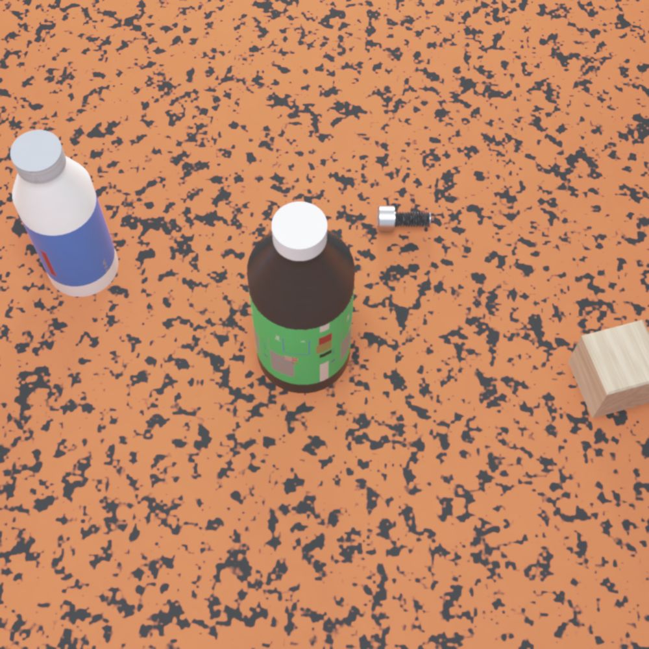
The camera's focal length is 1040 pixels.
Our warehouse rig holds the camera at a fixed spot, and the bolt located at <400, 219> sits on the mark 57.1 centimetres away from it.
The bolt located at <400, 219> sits 57.1 centimetres from the camera.
